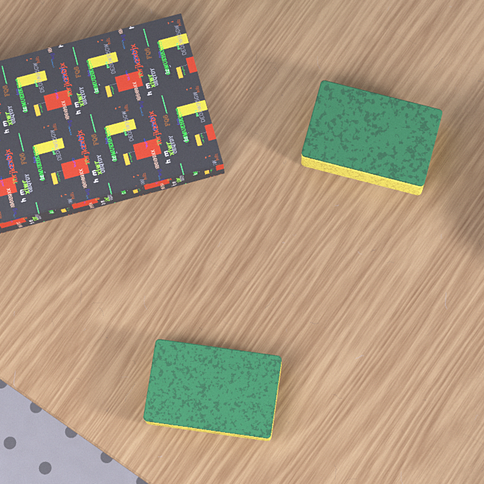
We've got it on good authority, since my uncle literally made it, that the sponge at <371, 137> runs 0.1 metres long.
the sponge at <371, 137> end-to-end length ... 0.1 metres
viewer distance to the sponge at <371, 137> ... 1.2 metres
